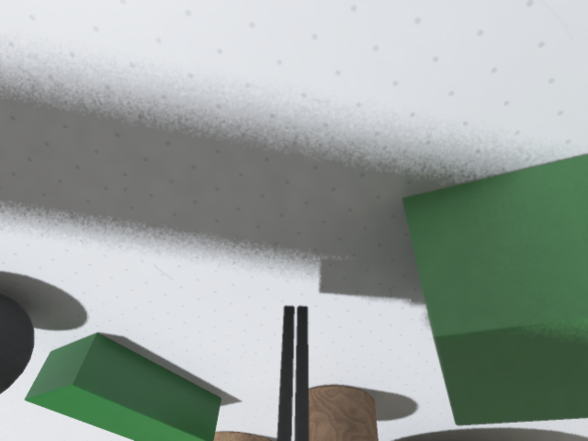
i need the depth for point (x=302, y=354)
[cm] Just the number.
9.9

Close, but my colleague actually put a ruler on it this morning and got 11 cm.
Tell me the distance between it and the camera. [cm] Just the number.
11

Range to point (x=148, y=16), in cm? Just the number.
8.5

